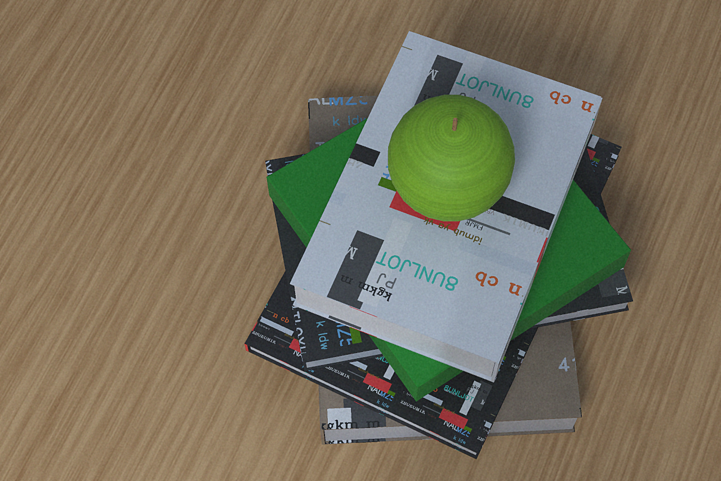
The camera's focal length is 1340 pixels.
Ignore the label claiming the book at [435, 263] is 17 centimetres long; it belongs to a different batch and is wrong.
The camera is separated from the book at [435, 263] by 76.5 centimetres.
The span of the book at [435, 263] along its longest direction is 18.7 centimetres.
